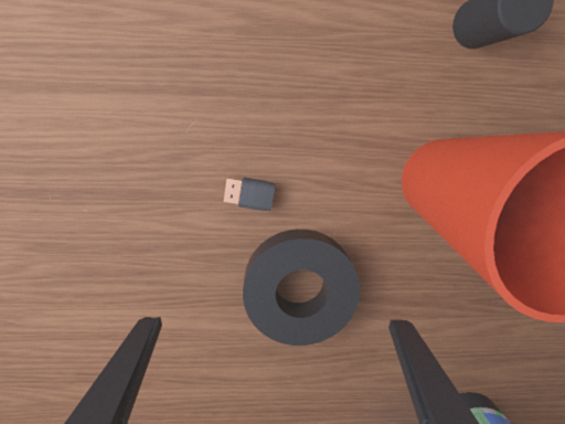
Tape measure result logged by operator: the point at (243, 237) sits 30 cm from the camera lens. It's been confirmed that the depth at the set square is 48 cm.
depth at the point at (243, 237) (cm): 30
